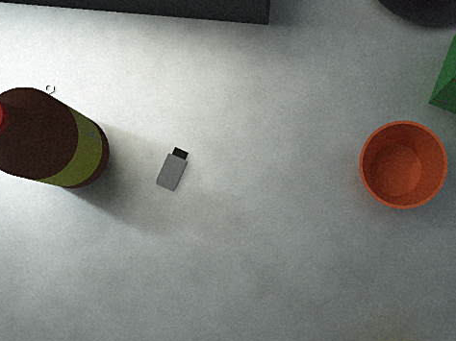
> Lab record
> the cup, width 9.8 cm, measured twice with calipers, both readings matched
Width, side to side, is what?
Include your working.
True size ≈ 9.8 cm (from the question)
There's nothing to calculate: the width is 9.8 cm.
